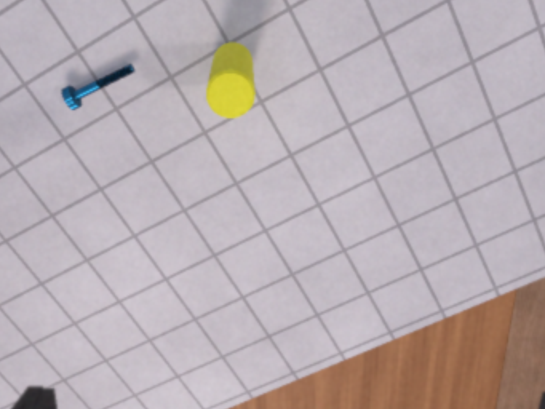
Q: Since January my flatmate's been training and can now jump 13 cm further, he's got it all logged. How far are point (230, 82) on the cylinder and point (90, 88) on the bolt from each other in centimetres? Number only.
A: 9
